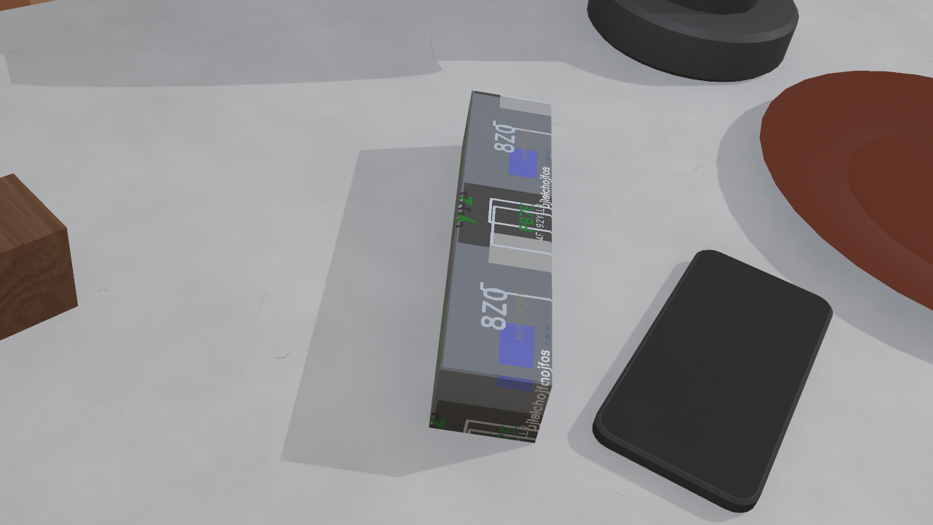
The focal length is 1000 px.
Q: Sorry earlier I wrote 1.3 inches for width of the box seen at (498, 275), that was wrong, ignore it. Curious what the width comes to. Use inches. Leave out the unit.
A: 1.7
